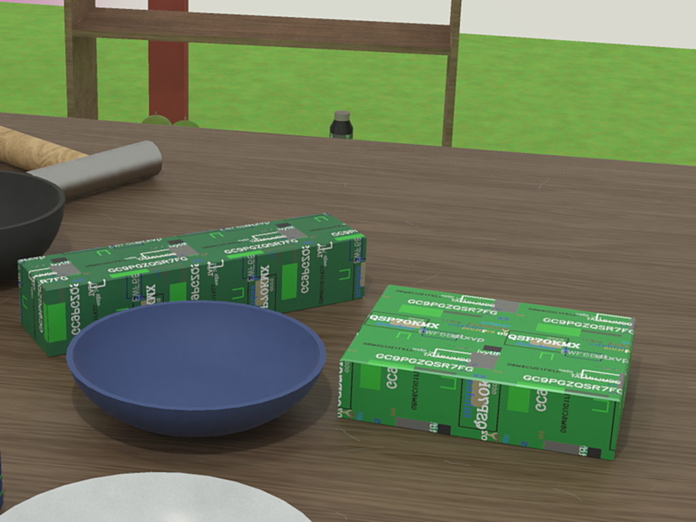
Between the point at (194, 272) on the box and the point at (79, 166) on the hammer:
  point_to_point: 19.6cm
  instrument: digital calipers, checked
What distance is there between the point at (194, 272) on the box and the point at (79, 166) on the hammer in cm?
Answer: 19.6cm.
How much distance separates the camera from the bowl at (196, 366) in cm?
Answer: 62.7cm.
